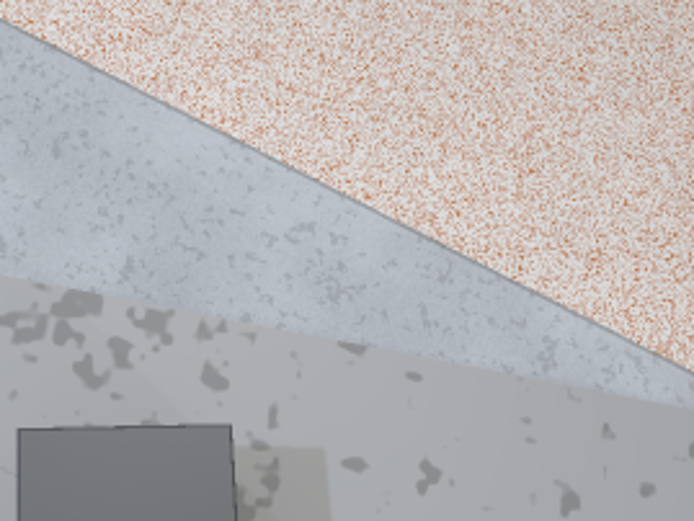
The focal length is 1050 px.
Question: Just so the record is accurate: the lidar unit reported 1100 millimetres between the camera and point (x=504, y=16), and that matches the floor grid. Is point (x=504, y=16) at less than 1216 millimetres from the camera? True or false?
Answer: true

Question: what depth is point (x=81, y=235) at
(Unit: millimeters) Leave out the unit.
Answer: 164

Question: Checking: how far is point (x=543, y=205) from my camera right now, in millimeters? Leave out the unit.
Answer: 1034

